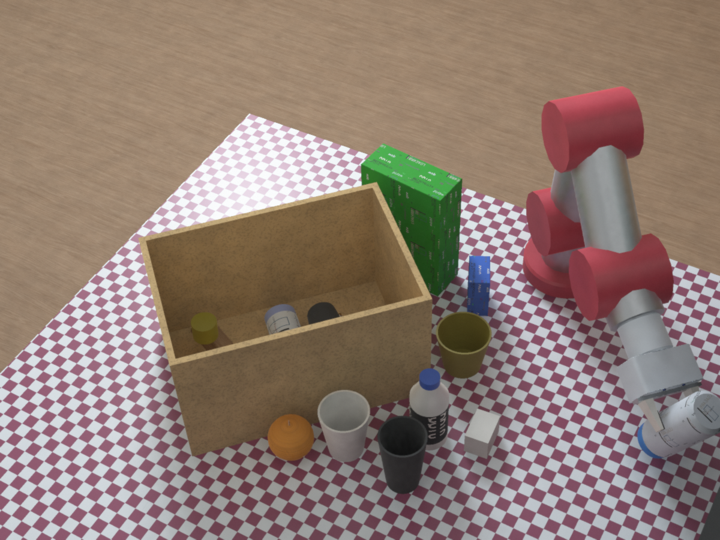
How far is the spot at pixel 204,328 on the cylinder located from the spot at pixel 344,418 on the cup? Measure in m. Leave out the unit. 0.26
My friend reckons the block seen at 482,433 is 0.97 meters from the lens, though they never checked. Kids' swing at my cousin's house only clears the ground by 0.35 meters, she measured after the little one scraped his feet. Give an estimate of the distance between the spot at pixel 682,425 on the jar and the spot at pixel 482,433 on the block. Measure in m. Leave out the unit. 0.29
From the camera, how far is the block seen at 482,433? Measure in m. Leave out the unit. 1.66
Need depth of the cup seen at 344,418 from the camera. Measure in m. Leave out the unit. 1.7
